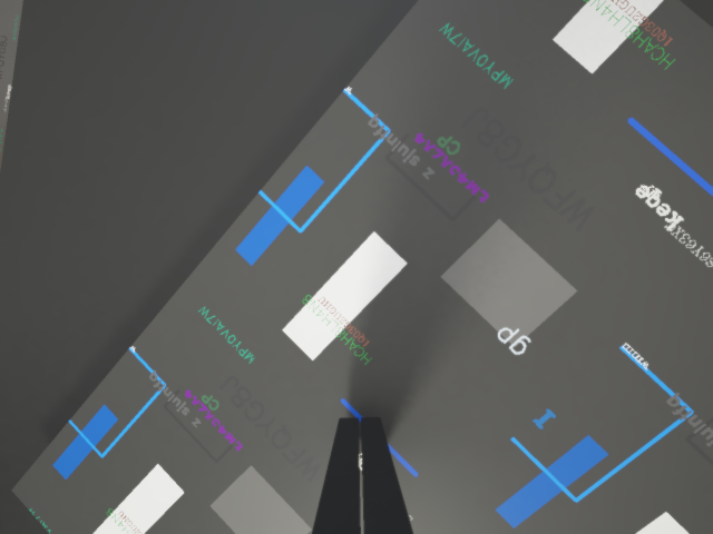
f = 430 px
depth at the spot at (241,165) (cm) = 12
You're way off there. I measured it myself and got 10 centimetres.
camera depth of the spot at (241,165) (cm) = 10
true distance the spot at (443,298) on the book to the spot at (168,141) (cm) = 7.4
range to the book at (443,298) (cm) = 8.4
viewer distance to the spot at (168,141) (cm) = 10.3
